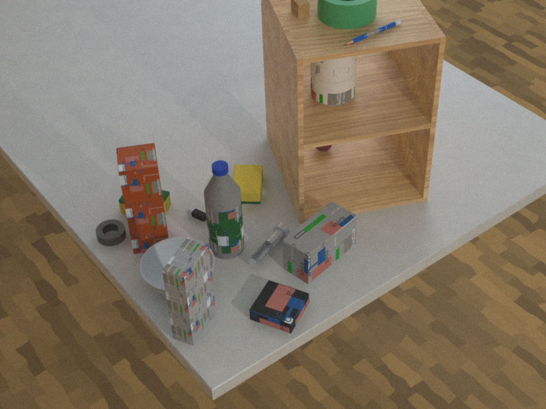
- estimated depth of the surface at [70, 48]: 2.32 metres.
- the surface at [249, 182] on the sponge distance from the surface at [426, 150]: 0.36 metres.
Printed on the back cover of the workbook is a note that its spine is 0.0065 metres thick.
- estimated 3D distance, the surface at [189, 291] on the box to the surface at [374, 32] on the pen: 0.56 metres.
